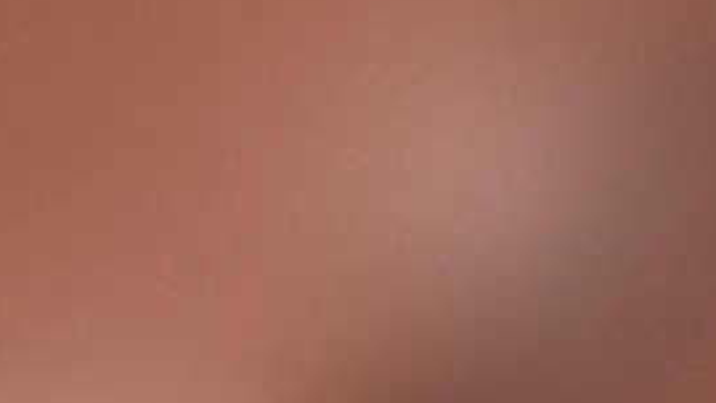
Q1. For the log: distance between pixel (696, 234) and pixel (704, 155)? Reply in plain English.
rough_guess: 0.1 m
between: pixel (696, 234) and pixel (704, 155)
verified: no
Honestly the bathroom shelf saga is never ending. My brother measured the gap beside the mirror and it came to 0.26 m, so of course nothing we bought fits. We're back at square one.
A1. Taking depth into account, pixel (696, 234) and pixel (704, 155) are 0.016 m apart.

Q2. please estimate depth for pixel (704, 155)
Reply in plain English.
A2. Along the camera's viewing axis, pixel (704, 155) is 0.127 m out.

